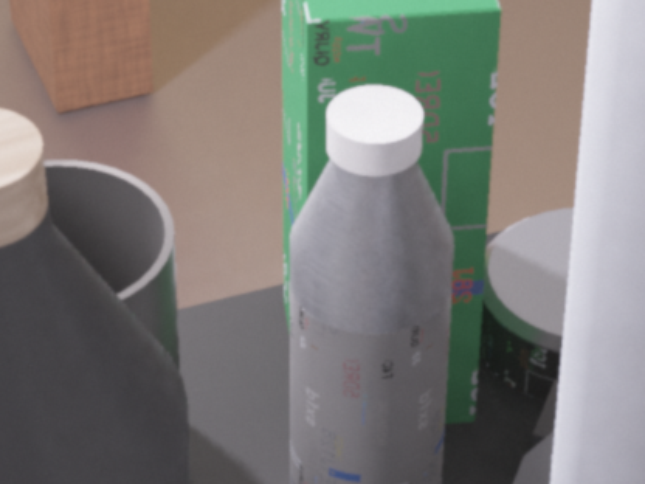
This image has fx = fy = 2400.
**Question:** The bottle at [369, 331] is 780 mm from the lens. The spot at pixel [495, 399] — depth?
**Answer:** 905 mm.

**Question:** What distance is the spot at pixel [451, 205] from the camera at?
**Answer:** 827 mm.

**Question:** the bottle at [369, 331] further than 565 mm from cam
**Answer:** Yes.

